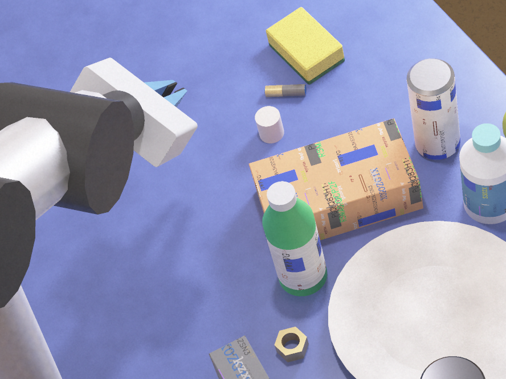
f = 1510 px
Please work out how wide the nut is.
Around 0.04m.
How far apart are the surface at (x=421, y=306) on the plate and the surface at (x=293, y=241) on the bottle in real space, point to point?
Around 0.17m.
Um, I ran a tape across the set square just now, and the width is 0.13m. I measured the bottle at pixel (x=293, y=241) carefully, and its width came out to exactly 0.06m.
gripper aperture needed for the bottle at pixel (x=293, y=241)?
0.06m.
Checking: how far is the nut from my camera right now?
Around 1.82m.
